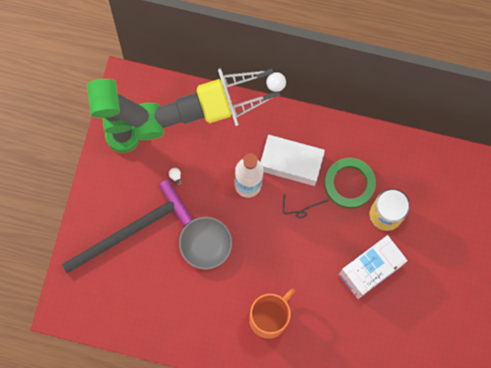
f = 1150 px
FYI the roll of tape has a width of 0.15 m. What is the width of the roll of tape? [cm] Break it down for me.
True size = 15.0 cm (from the question)
There's nothing to calculate: the width is 15.0 cm.
